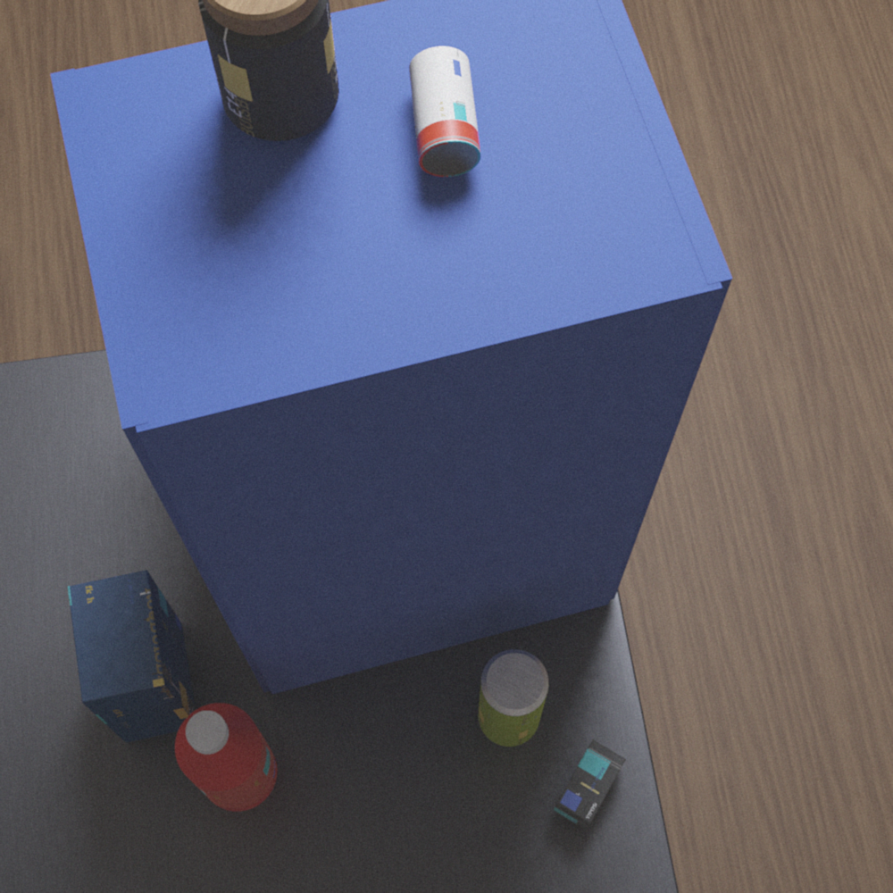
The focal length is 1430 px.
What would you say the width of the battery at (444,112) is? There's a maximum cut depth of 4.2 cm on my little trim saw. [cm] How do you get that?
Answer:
Distance ≈ 75.4 cm
Opposite edges: (414, 115), (474, 107)
Size in pixels = √((474 - 414)² + (115 - 107)²) = 61 px
Physical size = distance · size in pixels / focal length = 75.4 · 61 / 1430 = 3.2 cm
